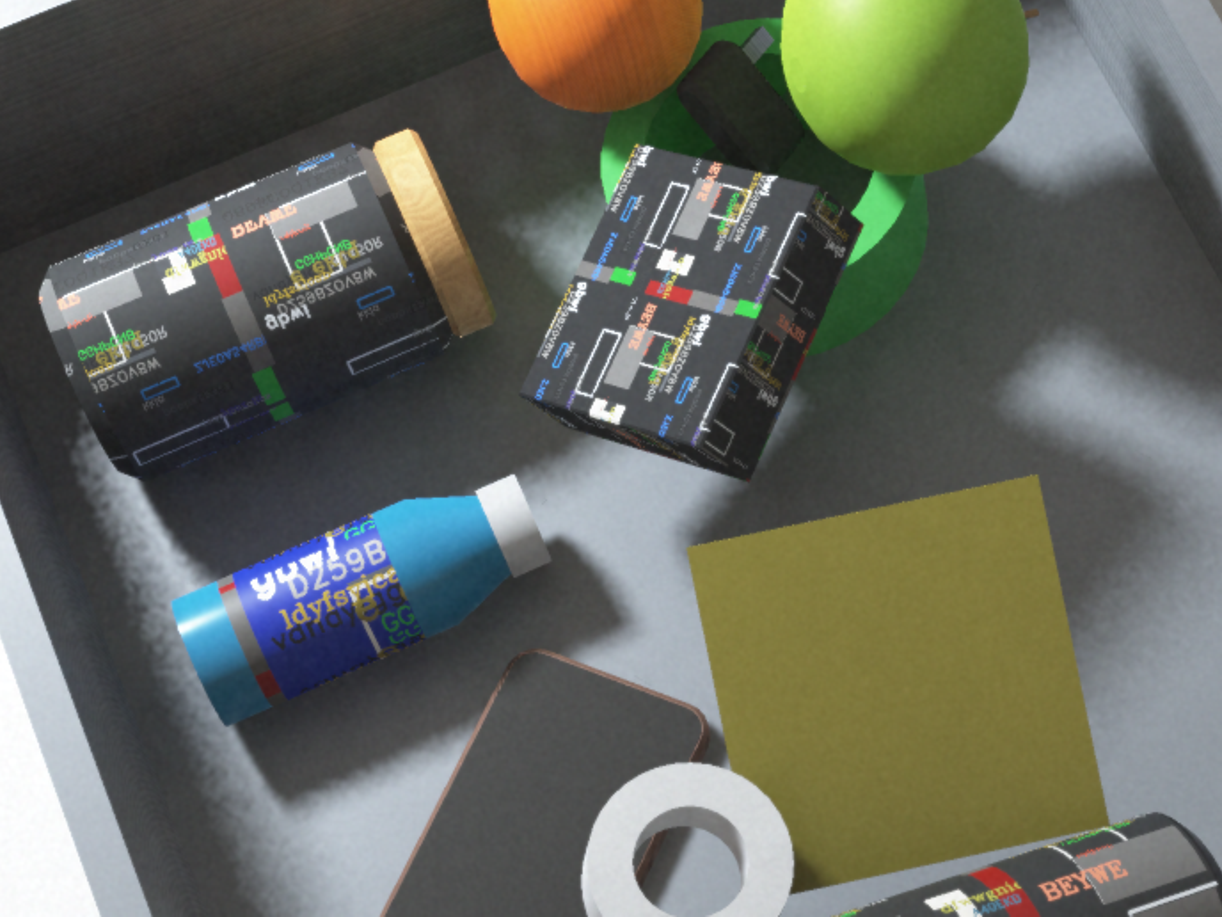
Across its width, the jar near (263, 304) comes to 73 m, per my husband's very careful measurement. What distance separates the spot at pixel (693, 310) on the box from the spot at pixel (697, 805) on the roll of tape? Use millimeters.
~165 mm
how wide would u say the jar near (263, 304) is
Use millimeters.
73 m can't be right. It looks like about 73 mm.
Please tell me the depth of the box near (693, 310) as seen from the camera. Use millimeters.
About 1067 mm.
